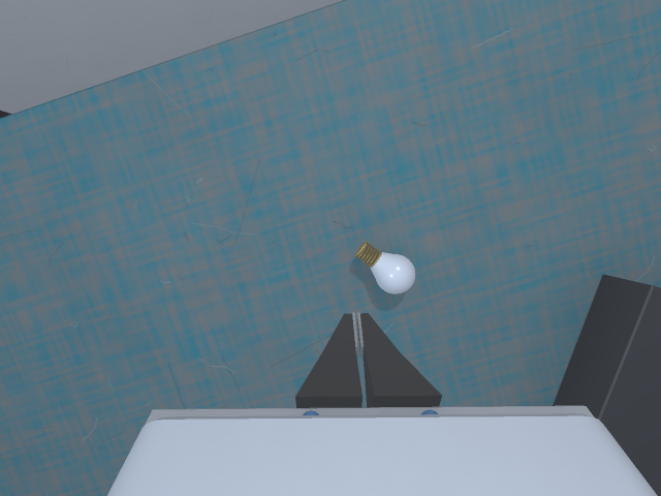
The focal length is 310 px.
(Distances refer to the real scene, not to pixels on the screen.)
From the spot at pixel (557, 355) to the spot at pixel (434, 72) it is 7.8 in.
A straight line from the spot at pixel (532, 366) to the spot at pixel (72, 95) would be 13.4 in long.
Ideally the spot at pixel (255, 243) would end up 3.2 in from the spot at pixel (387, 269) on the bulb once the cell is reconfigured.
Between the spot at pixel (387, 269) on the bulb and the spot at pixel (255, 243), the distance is 3.4 in.
